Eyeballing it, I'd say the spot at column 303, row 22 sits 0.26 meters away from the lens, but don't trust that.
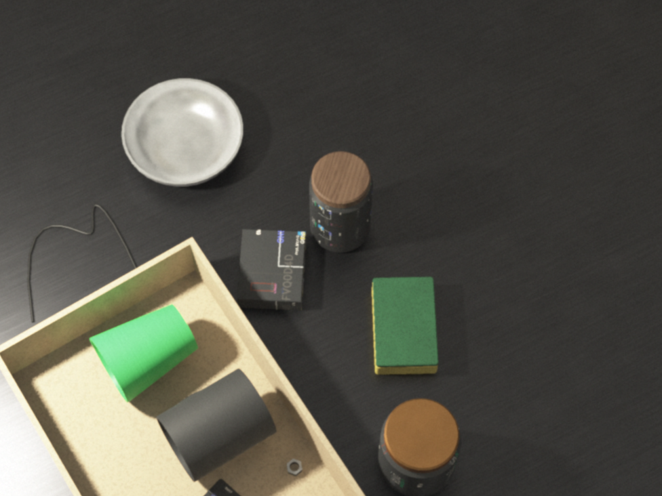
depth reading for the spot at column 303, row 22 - 1.87 meters.
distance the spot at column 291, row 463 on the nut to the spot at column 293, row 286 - 0.21 meters.
